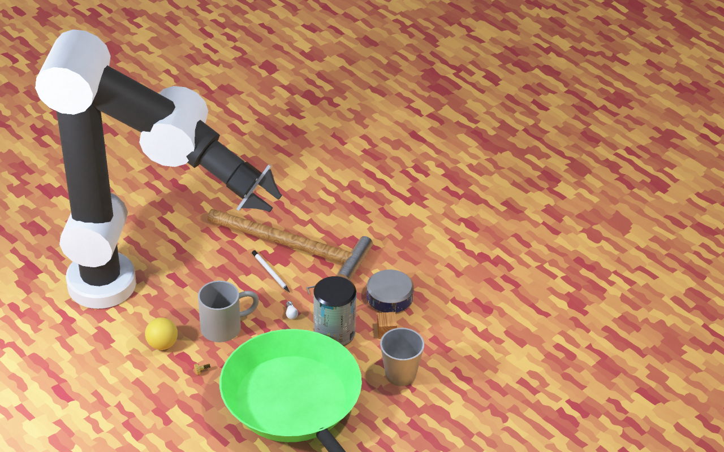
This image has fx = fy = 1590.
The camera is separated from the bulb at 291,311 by 283 centimetres.
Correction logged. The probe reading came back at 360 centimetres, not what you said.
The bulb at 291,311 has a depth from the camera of 360 centimetres.
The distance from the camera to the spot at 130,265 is 367 centimetres.
